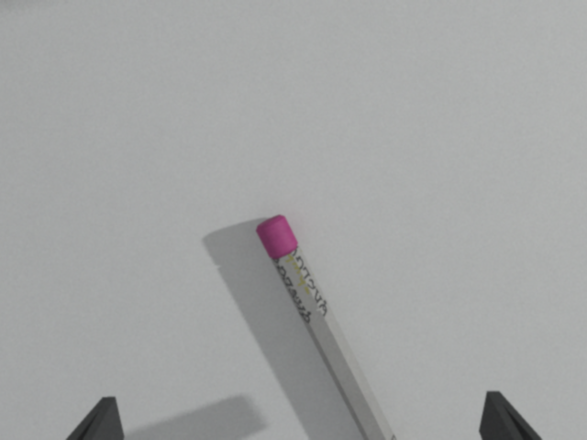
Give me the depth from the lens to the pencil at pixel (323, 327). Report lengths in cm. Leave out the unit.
14.2
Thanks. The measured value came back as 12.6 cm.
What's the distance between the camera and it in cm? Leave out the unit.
12.6
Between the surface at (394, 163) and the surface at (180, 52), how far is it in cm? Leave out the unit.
6.4
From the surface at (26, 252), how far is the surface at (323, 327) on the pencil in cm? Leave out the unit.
8.8
